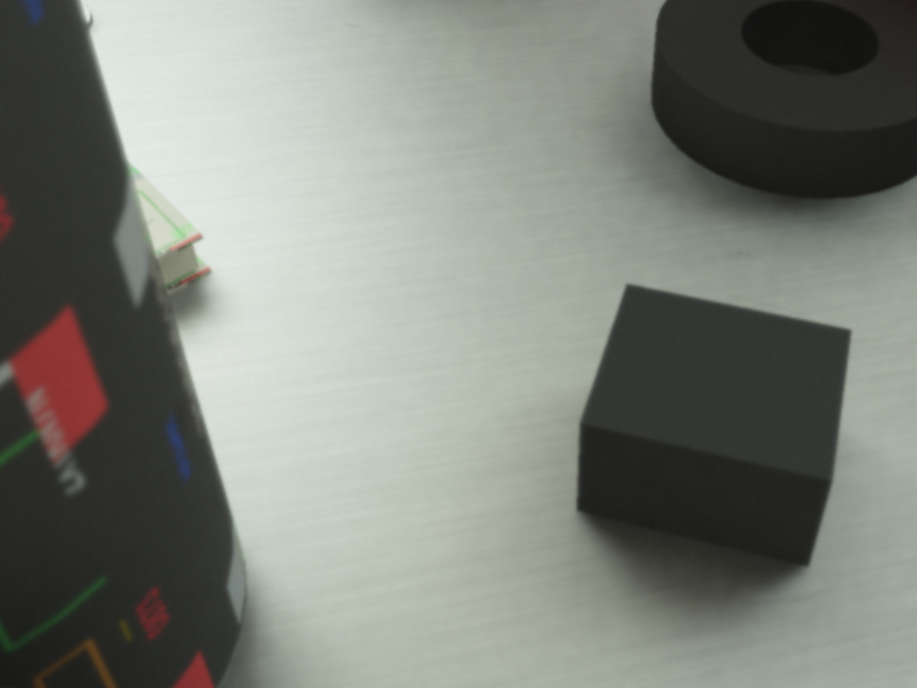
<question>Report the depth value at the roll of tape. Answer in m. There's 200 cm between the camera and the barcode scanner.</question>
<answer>0.25</answer>
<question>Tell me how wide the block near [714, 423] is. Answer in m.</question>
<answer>0.039</answer>
